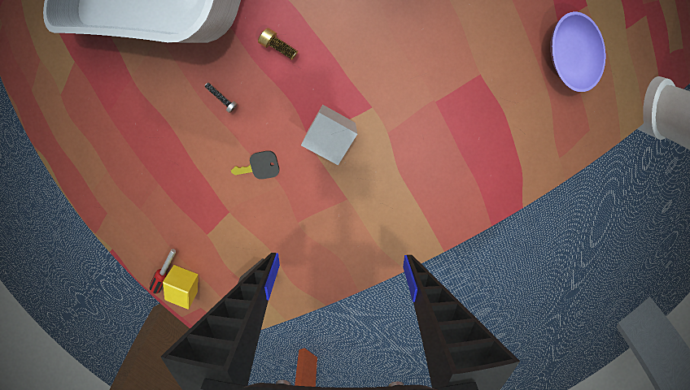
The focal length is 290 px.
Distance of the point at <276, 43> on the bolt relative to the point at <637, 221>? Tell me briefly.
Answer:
I'd say 221.2 cm.
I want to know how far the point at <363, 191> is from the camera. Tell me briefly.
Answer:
Around 28.6 cm.
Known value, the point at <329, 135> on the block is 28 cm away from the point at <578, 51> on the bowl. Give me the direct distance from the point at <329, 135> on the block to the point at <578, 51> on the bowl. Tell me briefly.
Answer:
Using the given value, 28 cm.
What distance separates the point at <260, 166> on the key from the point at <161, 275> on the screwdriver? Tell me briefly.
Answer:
I get 22.5 cm.
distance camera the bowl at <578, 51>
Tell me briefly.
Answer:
It's 21.1 cm away.
